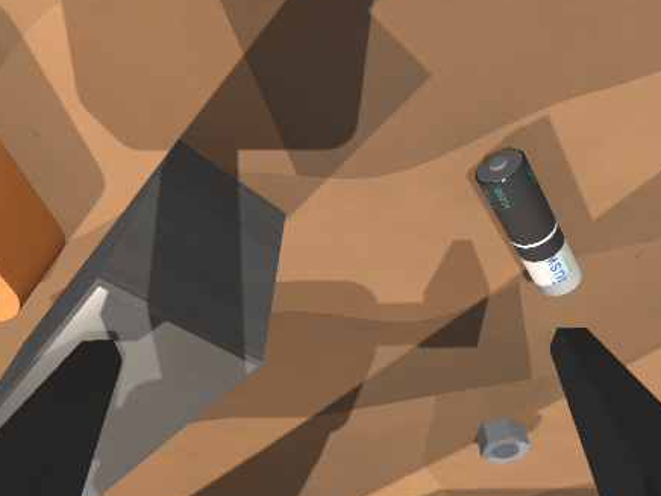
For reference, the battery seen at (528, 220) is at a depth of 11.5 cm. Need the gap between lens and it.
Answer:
11.5 cm
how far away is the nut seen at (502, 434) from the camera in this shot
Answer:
~18.1 cm
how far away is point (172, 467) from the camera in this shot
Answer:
~20.9 cm
